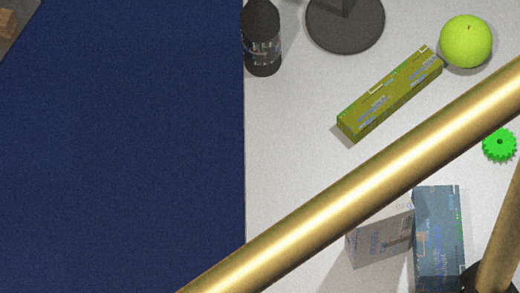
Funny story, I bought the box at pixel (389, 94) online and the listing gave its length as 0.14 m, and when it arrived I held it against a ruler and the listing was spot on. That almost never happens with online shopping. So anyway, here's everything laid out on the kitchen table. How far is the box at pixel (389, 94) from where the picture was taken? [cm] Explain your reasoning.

Actual size ≈ 14.0 cm (your figure)
Opposite edges: (343, 132), (436, 55)
Size in the image = √((436 - 343)² + (132 - 55)²) = 121 px
Focal length ≈ 1370 px
Depth = focal length × actual size / size in the image = 1370 × 14.0 / 121 = 158.5 cm
